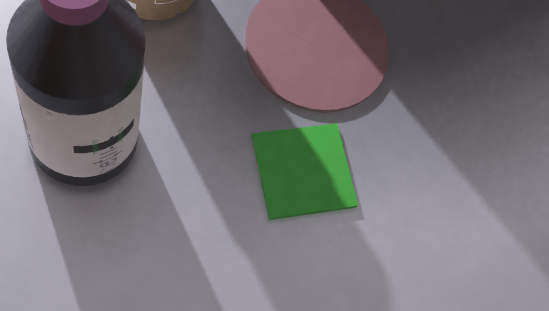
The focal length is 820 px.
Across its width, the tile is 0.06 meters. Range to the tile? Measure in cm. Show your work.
Actual span: about 6.0 cm (as stated)
Edge pixels: (260, 176), (347, 164)
Span in the image = sqrt((347 - 260)^2 + (176 - 164)^2) = 88 px
Distance = focal length * actual span / span in the image = 820 * 6.0 / 88 = 55.9 cm
